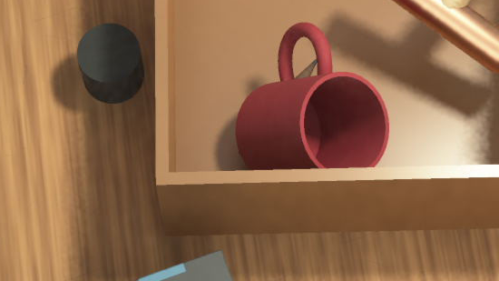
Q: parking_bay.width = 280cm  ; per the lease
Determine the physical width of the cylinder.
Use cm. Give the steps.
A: Distance ≈ 108.6 cm
Endpoints: (80, 68), (140, 58)
Size in the image = √((140 − 80)² + (68 − 58)²) = 61 px
Focal length ≈ 1570 px
Real size = distance × size in the image / focal length = 108.6 × 61 / 1570 = 4.2 cm
